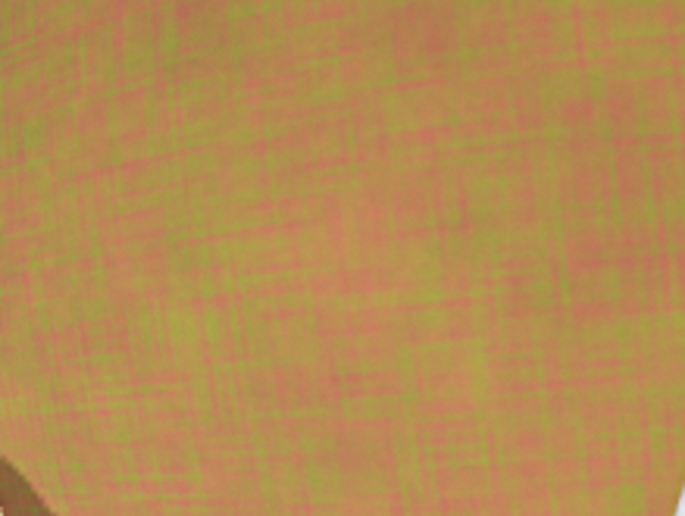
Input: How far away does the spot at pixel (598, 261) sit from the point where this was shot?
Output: 13.5 cm
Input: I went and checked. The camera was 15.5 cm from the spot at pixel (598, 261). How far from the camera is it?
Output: 15.5 cm
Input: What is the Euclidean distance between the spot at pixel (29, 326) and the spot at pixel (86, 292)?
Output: 2.4 cm
